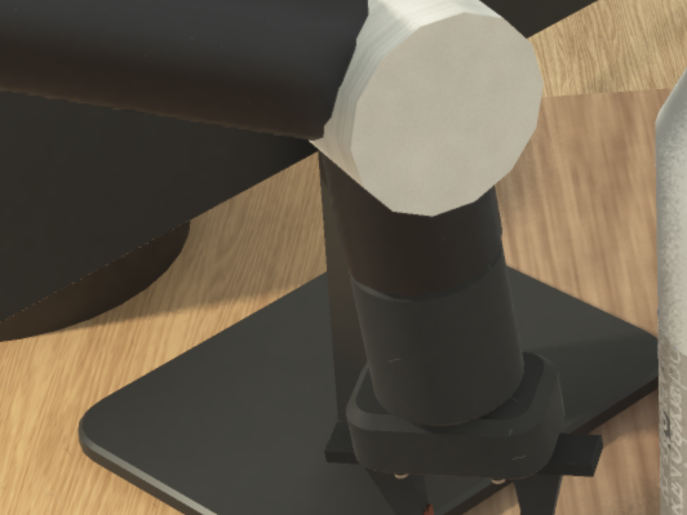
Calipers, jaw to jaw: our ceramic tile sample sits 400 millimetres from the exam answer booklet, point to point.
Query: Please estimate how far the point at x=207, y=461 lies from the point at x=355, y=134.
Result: They're about 419 millimetres apart.
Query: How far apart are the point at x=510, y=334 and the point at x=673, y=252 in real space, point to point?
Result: Approximately 101 millimetres.
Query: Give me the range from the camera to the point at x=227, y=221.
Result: 1589 millimetres from the camera.
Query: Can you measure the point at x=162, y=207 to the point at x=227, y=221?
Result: I'd say 284 millimetres.
